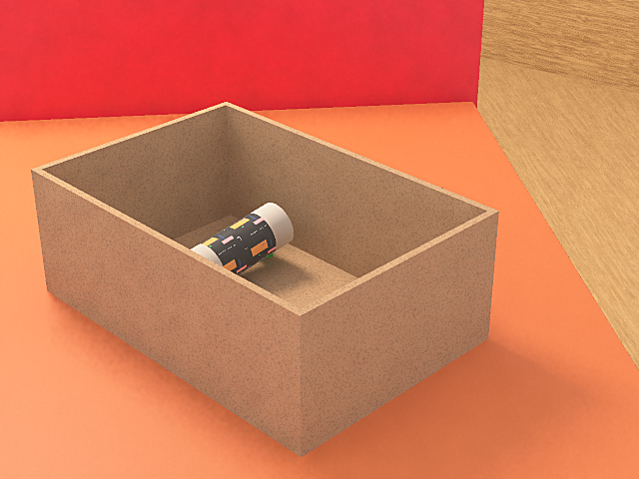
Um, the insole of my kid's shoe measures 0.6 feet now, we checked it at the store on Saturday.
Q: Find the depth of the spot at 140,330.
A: 5.6 feet
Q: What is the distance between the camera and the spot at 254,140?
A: 6.5 feet
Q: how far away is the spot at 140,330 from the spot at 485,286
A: 1.7 feet
